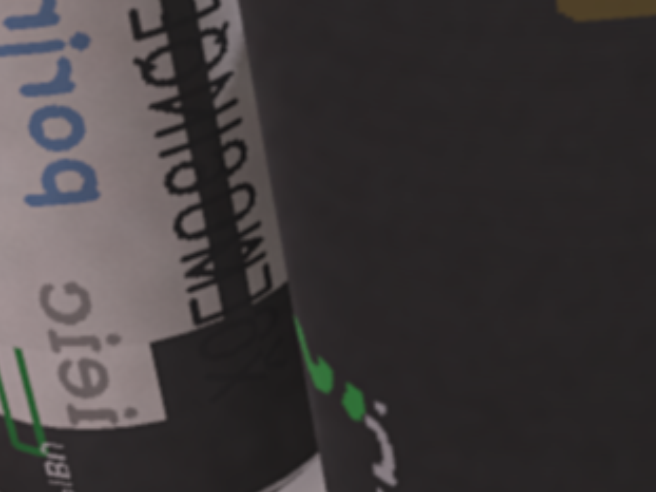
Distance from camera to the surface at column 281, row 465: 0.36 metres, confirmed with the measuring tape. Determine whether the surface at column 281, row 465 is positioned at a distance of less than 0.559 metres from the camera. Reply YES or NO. YES
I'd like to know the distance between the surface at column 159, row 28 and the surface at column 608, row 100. roughly 0.128 metres
